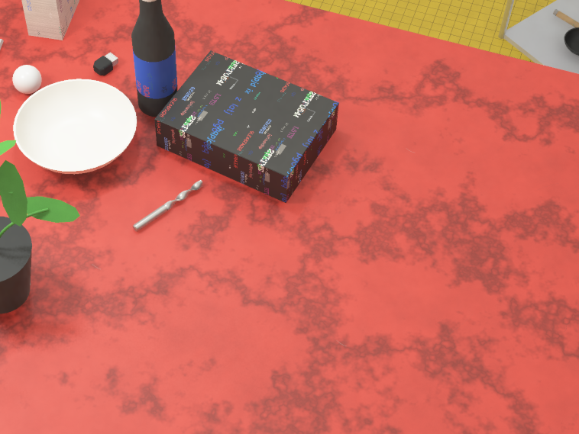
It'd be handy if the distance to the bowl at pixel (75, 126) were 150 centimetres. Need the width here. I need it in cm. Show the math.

Distance from the camera ≈ 161.9 cm
Opposite edges: (14, 126), (135, 126)
Size in pixels = 135 - 14 = 121 px
Focal length ≈ 1130 px
Actual size = distance from the camera * size in pixels / focal length = 161.9 * 121 / 1130 = 17.3 cm
